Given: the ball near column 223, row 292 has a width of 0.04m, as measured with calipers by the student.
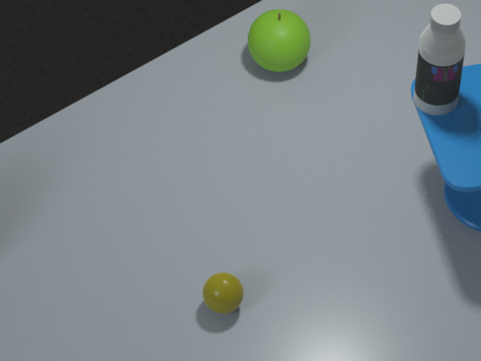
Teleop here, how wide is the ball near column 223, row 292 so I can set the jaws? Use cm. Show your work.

Physical size = 4.0 cm (given)
Answer: 4.0 cm
